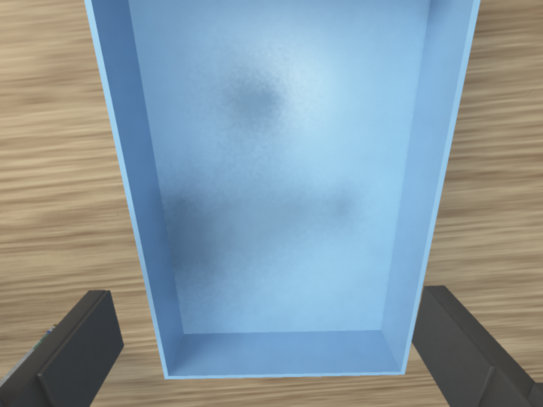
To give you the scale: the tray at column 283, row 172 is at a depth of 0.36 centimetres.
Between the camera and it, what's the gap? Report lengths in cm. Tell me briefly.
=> I think there's been a mix-up: it looks like 20.4 centimetres, not 0.36 centimetres.
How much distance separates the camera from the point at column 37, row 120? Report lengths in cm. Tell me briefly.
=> 19.3 centimetres from the camera.
